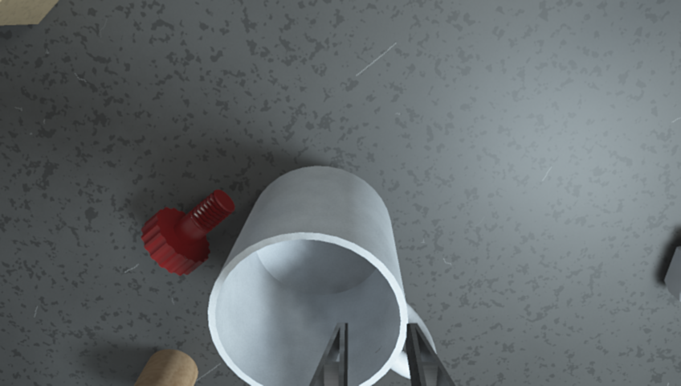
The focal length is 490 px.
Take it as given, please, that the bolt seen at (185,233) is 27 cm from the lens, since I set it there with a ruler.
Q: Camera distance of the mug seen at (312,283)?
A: About 30.6 cm
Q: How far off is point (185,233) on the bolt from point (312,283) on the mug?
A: About 8.5 cm
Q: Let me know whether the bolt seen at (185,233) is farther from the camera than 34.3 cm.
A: No
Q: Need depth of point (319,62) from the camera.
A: About 26.3 cm
